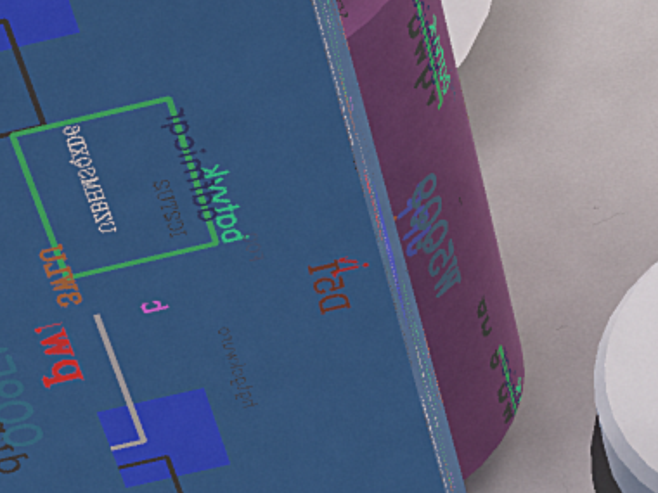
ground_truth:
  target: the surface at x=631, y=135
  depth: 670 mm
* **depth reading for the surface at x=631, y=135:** 670 mm
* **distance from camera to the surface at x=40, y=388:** 355 mm
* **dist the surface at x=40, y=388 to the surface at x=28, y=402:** 3 mm
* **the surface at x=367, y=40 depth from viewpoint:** 521 mm
